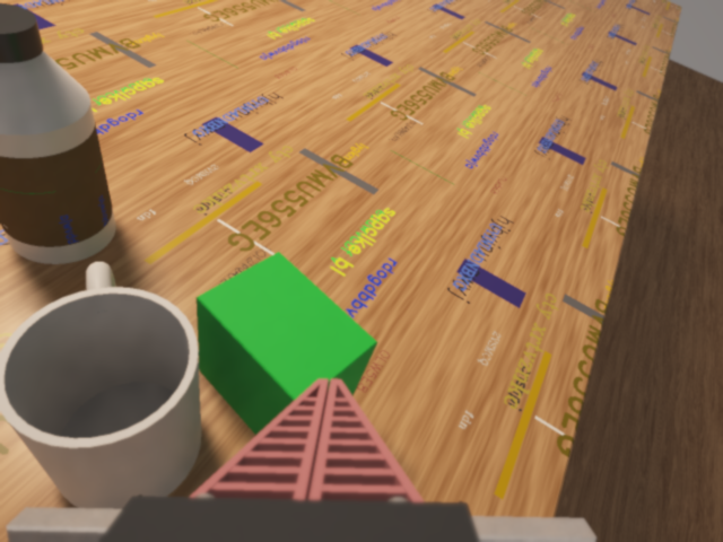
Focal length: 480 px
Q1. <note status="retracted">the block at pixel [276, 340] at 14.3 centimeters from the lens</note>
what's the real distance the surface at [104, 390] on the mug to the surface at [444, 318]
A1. around 20.9 centimeters

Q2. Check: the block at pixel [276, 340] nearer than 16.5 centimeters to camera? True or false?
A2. false

